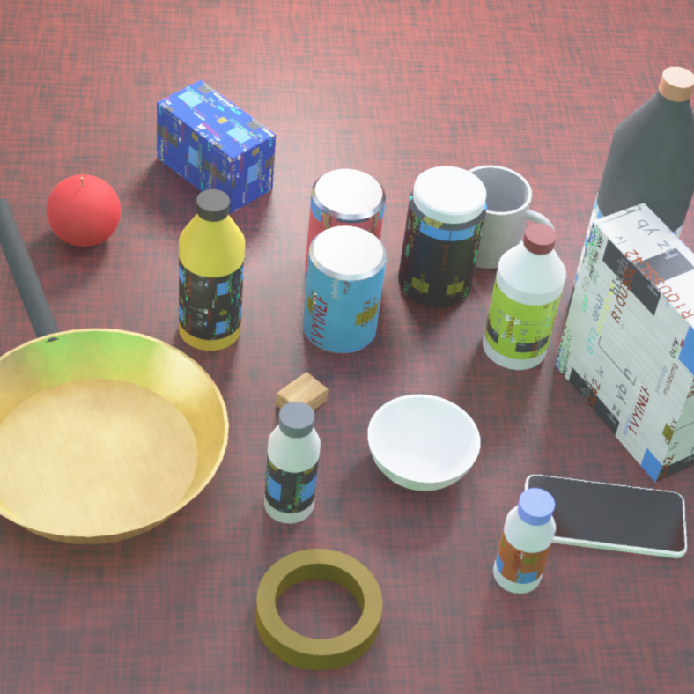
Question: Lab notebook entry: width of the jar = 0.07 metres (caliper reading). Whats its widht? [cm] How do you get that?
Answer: Real size = 7.0 cm (given)
There's nothing to calculate: the width is 7.0 cm.
